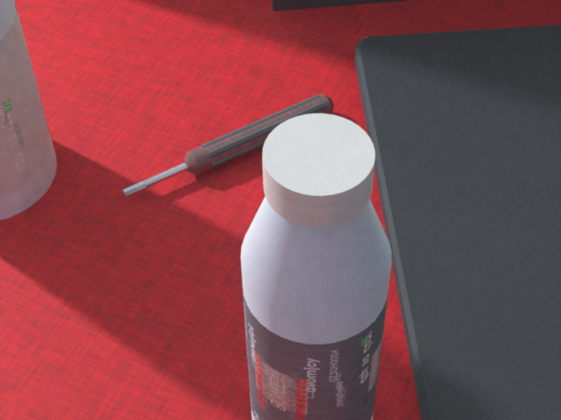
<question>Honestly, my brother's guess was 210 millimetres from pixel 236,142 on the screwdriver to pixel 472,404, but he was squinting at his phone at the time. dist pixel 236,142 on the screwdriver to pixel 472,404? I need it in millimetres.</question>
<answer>162 millimetres</answer>
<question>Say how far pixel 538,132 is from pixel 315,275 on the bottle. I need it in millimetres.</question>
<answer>214 millimetres</answer>
